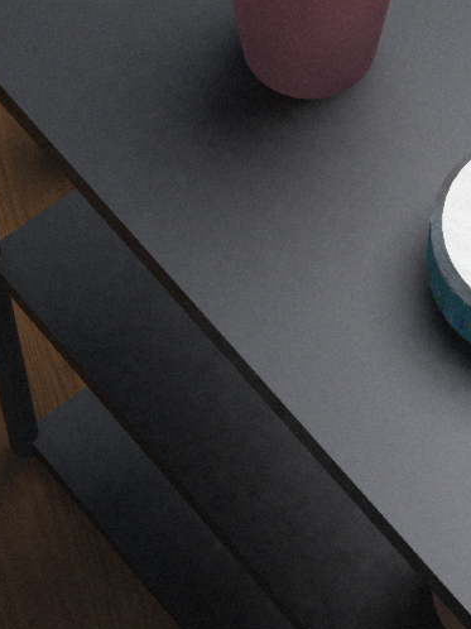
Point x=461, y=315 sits 0.902 m from the camera.
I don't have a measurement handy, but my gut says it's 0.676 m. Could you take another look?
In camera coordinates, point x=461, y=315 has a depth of 0.902 m.
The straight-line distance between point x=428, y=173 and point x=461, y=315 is 0.073 m.
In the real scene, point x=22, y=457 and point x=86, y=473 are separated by 0.043 m, point to point.
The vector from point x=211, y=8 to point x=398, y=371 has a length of 0.172 m.
